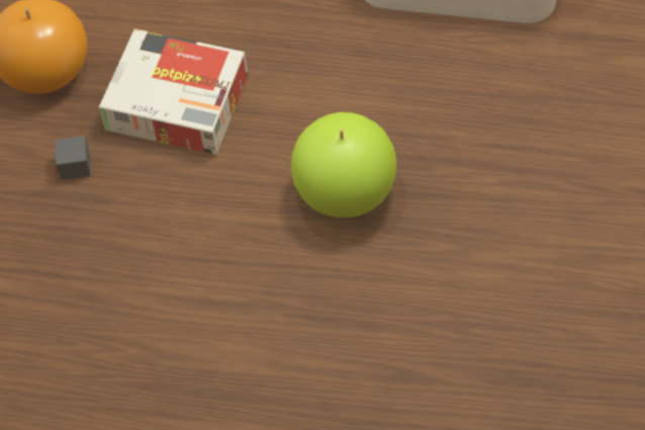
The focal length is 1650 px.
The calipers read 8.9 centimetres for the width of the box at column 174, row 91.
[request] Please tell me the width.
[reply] 8.9 centimetres, going by the figure you gave.
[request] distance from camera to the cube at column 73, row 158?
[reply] 113.4 centimetres.
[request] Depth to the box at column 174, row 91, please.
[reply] Depth: 115.4 centimetres.
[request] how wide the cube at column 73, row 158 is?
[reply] 2.3 centimetres
